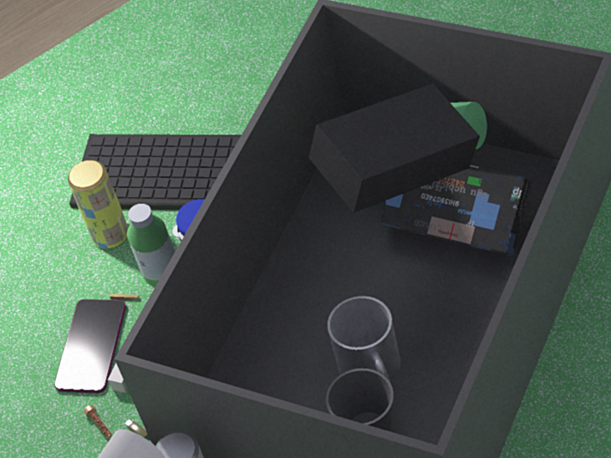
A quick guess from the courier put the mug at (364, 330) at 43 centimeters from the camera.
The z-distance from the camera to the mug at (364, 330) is 211 centimeters.
